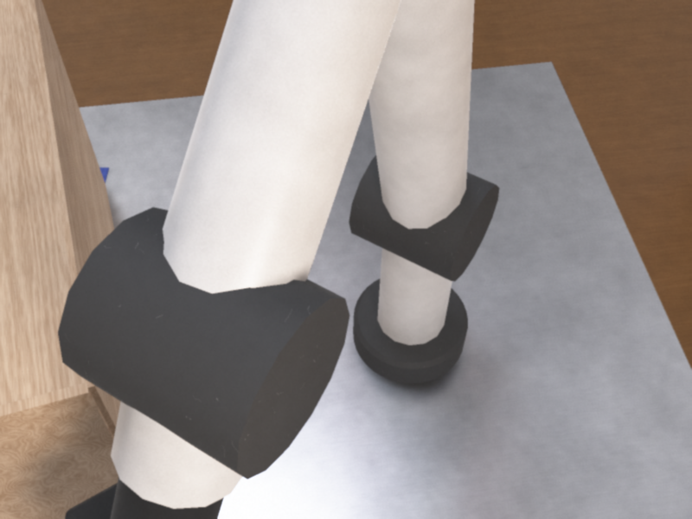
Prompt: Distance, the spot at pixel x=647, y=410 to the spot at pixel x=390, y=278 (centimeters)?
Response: Straight line: 26.9 cm.

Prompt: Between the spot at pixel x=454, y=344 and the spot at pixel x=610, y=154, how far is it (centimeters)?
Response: roughly 117.3 cm

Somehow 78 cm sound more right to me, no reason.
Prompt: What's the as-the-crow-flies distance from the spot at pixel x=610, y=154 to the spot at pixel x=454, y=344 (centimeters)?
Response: Somewhere around 117.3 cm.

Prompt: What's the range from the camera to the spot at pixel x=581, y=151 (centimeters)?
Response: The camera is 91.8 cm from the spot at pixel x=581, y=151.

